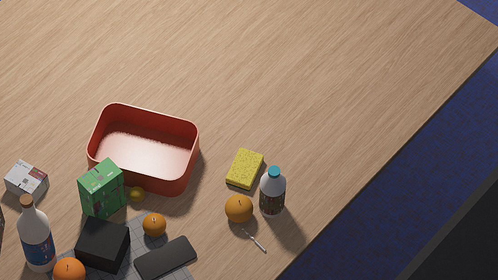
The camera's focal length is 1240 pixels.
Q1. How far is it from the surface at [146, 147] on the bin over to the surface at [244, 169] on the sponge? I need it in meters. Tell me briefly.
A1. Roughly 0.27 meters.

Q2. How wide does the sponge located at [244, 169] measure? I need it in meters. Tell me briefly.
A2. Around 0.07 meters, I'd say.

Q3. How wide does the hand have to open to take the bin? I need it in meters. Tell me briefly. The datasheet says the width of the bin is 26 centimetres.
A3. 0.26 meters wide.

